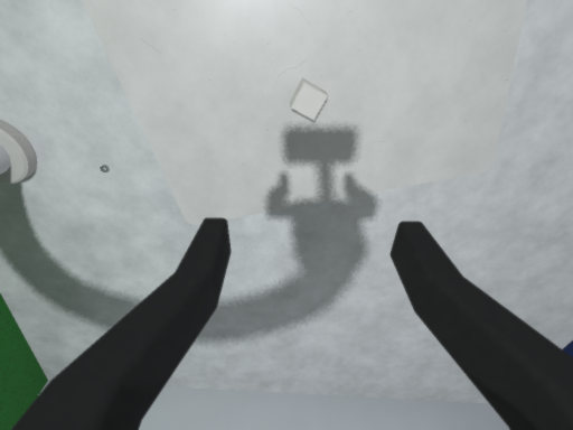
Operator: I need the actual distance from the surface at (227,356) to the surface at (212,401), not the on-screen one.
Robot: The direct distance between the surface at (227,356) and the surface at (212,401) works out to 15.9 centimeters.
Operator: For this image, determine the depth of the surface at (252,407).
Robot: Measured from the camera, the surface at (252,407) is 73.9 centimeters away.
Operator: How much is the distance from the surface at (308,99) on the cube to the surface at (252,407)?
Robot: From the surface at (308,99) on the cube to the surface at (252,407) it is 75.1 centimeters.
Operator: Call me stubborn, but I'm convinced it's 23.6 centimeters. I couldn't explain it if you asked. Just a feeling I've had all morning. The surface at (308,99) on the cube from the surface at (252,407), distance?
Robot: Going straight from the surface at (308,99) on the cube to the surface at (252,407) covers 75.1 centimeters.
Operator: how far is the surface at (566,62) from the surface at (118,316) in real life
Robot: The Euclidean distance from the surface at (118,316) to the surface at (566,62) measures 83 centimeters.
